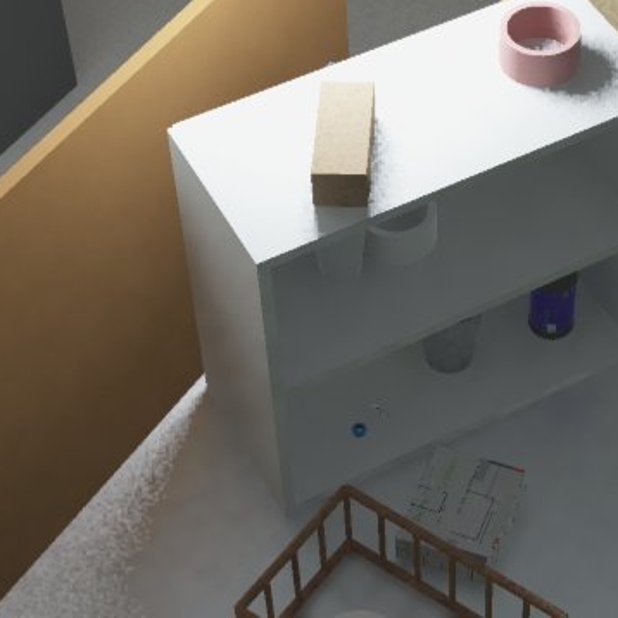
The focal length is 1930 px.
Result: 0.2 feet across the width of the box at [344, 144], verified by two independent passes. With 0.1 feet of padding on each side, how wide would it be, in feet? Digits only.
0.4
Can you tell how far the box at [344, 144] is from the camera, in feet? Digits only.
6.7
